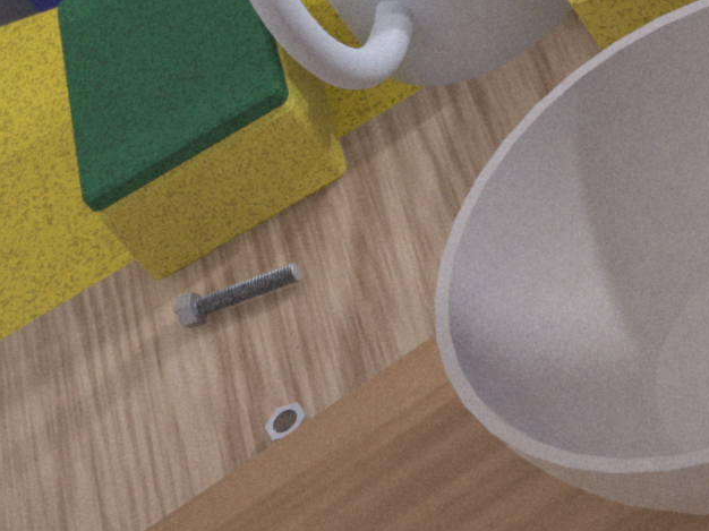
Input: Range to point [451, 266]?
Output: Roughly 19.6 inches.
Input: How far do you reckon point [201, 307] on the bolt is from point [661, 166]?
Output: Roughly 5.8 inches.
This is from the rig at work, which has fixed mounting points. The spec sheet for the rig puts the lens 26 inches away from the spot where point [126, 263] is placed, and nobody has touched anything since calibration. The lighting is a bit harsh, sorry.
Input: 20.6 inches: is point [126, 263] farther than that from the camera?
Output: Yes.
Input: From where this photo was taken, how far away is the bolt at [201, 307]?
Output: Roughly 24.5 inches.
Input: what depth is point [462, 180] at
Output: Roughly 24 inches.
